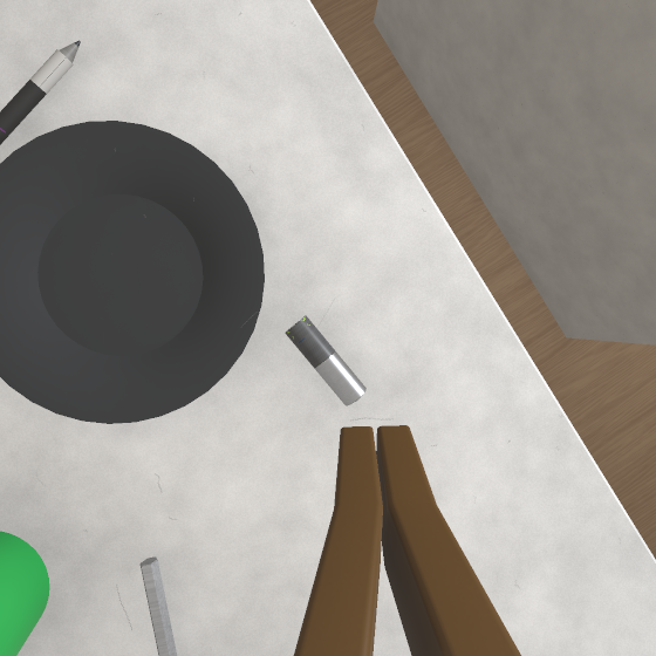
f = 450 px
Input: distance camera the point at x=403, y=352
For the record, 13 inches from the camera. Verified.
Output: 13 inches
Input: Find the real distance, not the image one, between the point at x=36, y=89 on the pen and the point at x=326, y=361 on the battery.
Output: 10.5 inches
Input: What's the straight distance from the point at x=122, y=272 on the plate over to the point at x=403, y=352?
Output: 8.2 inches
